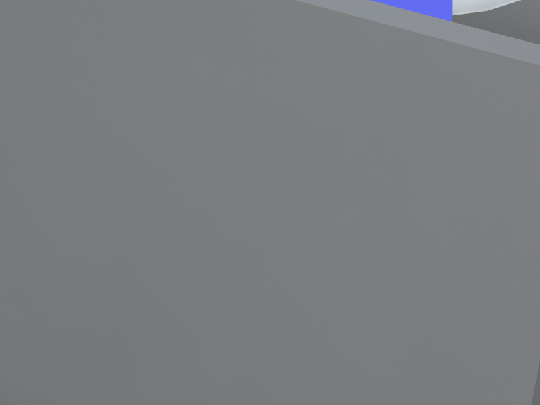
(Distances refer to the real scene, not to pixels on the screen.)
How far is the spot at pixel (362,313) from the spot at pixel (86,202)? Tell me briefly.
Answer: Estimated: 7.8 cm.
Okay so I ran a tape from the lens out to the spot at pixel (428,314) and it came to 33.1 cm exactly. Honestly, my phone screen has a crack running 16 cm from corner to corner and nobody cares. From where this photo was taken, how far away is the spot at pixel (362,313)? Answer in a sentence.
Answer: It's 33.9 cm away.
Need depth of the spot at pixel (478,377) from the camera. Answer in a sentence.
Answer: The camera is 33.2 cm from the spot at pixel (478,377).
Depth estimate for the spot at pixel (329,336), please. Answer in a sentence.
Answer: The camera is 34.6 cm from the spot at pixel (329,336).
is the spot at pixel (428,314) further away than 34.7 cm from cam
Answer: No.
